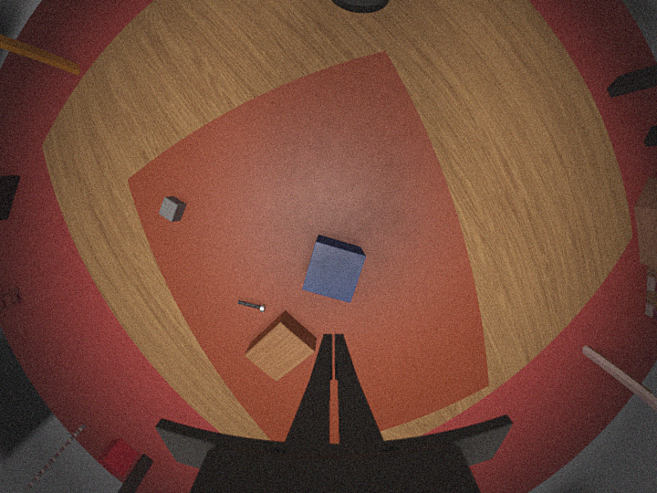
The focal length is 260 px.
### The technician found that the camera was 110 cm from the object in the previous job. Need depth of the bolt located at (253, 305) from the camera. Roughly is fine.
~32 cm

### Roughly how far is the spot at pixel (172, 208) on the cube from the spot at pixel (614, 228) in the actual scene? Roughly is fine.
~80 cm

